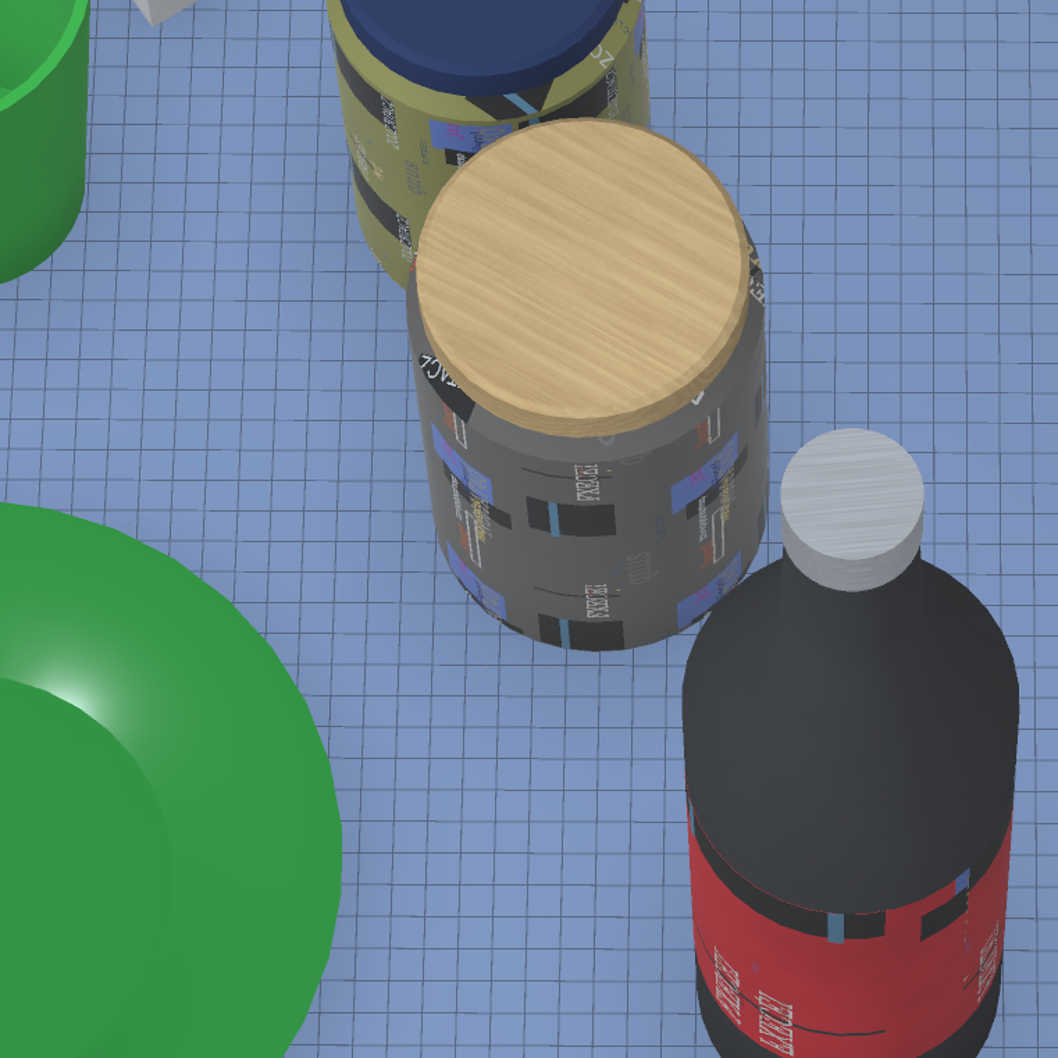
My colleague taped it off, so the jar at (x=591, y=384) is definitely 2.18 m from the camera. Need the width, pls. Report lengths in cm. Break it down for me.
Distance = 218.0 cm (your figure)
Edges: (416, 391), (765, 377)
Size in the image = √((765 - 416)² + (391 - 377)²) = 349 px
Focal length ≈ 6770 px
Physical size = distance × size in the image / focal length = 218.0 × 349 / 6770 = 11.2 cm
